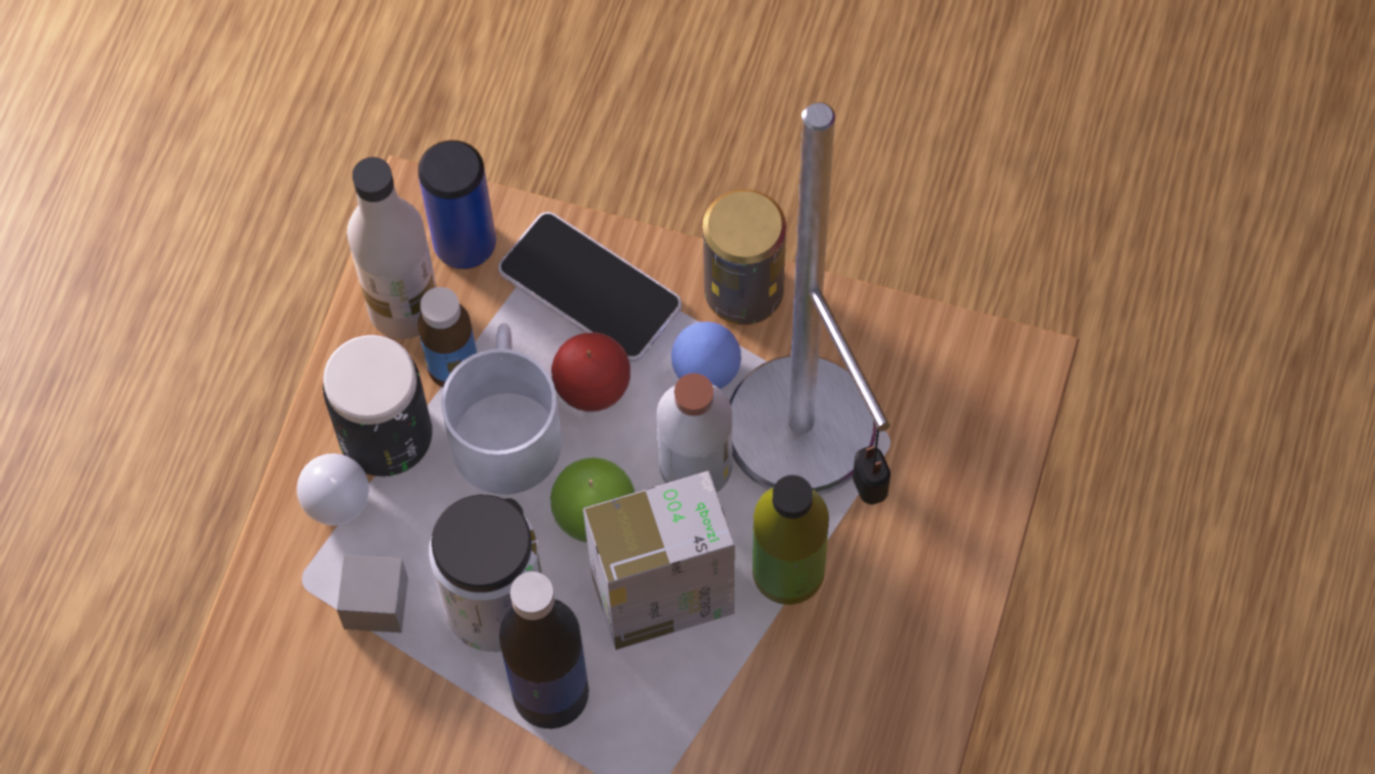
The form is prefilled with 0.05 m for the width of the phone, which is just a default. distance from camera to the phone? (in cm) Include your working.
True size ≈ 7.0 cm
Edges: (567, 320), (612, 252)
Apparent size = √((612 − 567)² + (320 − 252)²) = 82 px
Focal length ≈ 2840 px
Distance from the camera = focal length × true size / apparent size = 2840 × 7.0 / 82 = 242.4 cm
